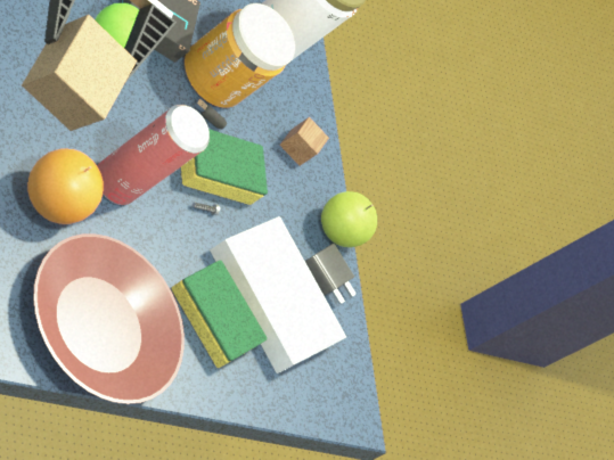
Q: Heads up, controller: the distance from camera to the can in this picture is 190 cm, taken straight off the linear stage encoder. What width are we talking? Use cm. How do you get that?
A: Depth = 190.0 cm (your figure)
Endpoints: (136, 134), (167, 175)
Size in the image = √((167 − 136)² + (175 − 134)²) = 51 px
Focal length ≈ 1930 px
Real size = depth × size in the image / focal length = 190.0 × 51 / 1930 = 5.0 cm
